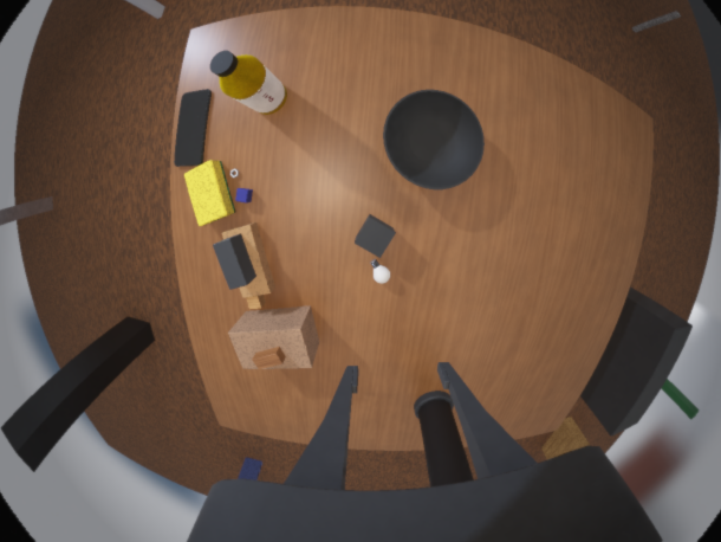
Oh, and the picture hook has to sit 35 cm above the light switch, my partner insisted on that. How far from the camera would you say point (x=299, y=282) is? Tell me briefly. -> The camera is separated from point (x=299, y=282) by 45.2 cm.
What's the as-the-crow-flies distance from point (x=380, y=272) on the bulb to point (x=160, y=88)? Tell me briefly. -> The direct distance between point (x=380, y=272) on the bulb and point (x=160, y=88) works out to 178.8 cm.
